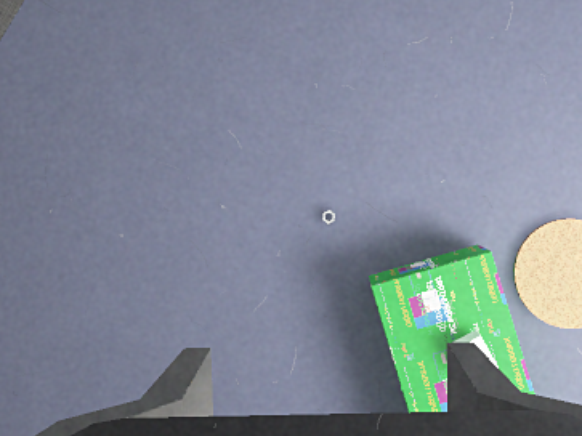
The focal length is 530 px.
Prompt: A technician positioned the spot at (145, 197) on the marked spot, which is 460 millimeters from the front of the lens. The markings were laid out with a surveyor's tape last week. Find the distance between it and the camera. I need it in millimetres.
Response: 460 millimeters

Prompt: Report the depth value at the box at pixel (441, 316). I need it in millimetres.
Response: 399 millimeters

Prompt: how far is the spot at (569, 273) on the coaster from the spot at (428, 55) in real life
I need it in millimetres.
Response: 209 millimeters

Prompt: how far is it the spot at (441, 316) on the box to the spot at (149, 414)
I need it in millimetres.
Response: 323 millimeters

